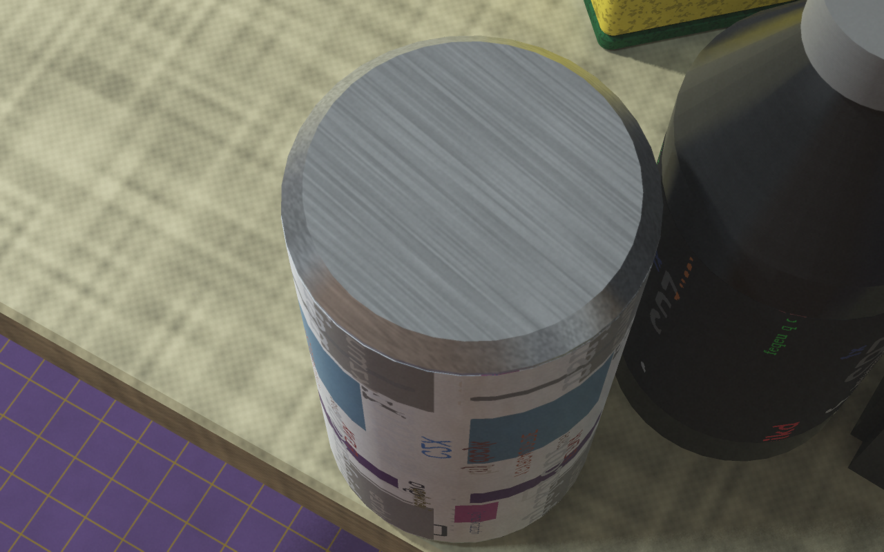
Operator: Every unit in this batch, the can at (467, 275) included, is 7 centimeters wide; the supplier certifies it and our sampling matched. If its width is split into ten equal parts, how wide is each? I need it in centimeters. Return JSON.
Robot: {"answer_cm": 0.7}
